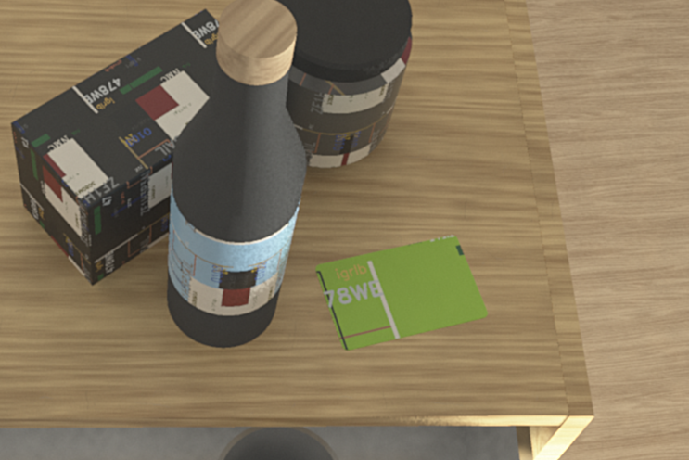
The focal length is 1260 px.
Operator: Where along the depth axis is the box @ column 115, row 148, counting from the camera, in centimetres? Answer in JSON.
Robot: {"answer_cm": 62.4}
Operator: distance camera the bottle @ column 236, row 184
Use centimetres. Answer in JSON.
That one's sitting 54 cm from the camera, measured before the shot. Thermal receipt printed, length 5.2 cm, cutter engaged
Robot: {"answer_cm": 54}
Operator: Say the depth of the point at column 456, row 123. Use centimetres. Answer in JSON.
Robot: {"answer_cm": 76.7}
